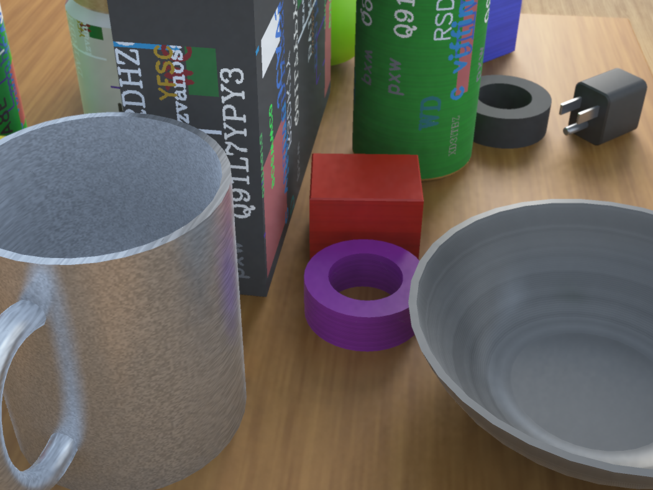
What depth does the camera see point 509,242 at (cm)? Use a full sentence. The distance from the camera to point 509,242 is 38 cm.
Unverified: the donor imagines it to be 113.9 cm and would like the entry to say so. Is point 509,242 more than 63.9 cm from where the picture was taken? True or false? False.
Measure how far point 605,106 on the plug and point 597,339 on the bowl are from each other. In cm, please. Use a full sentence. From point 605,106 on the plug to point 597,339 on the bowl it is 16.9 cm.
